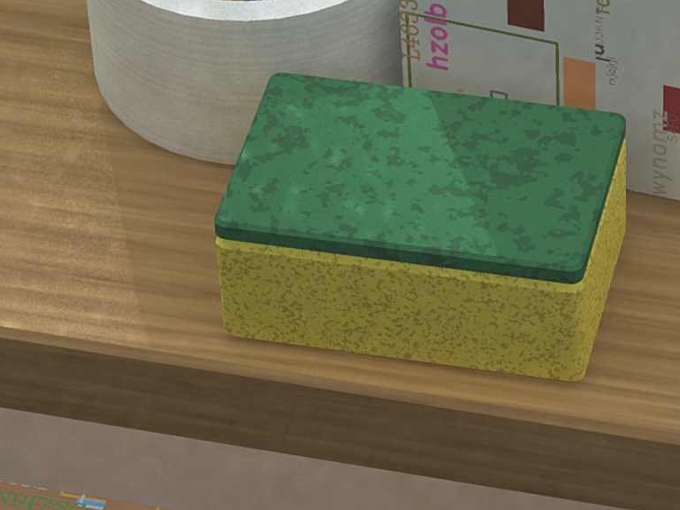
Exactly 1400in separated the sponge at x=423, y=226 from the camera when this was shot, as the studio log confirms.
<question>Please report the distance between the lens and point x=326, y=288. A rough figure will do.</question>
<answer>That's 39in.</answer>
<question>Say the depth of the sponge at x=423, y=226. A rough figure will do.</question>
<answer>About 38in, going by the photo. Is 1400in a typo?</answer>
